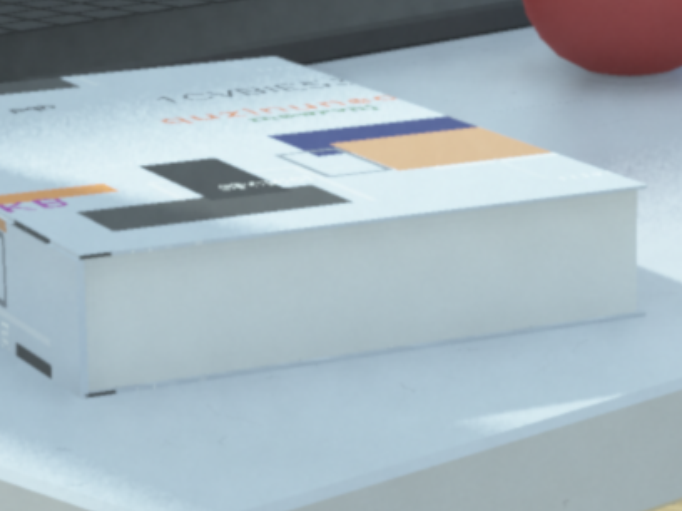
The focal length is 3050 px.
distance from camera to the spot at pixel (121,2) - 119cm
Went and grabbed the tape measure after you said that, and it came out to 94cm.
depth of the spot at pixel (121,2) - 94cm
